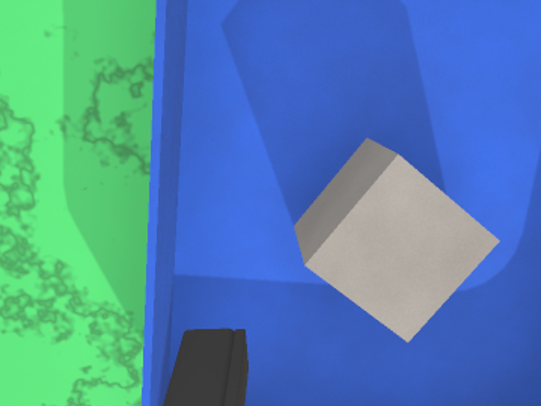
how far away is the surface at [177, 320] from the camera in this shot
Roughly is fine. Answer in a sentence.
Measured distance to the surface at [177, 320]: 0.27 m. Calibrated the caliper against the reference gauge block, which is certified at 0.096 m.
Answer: The z-distance from the camera to the surface at [177, 320] is 0.27 m.
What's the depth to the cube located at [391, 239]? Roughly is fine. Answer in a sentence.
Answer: The cube located at [391, 239] has a depth from the camera of 0.2 m.
